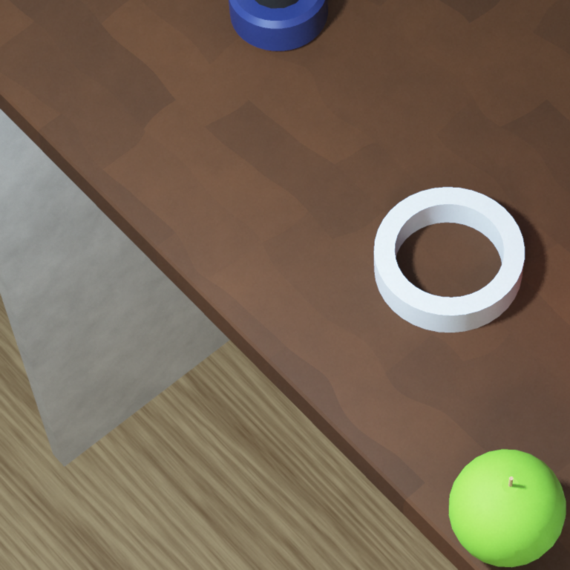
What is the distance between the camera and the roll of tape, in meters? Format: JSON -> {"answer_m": 1.39}
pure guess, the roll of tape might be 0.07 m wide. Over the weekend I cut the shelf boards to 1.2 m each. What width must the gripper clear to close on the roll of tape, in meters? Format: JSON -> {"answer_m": 0.1}
